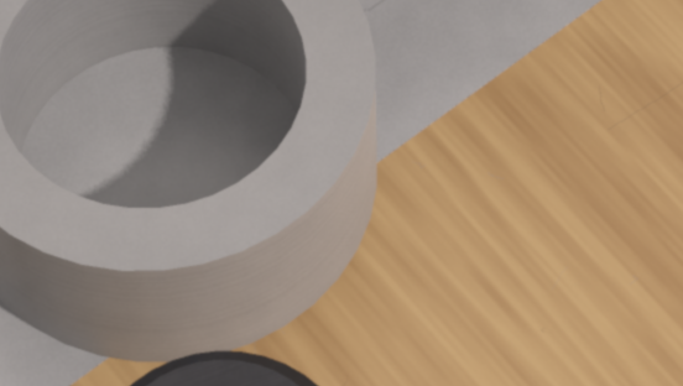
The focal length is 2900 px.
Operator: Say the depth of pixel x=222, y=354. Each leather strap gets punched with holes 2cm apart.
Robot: 58cm
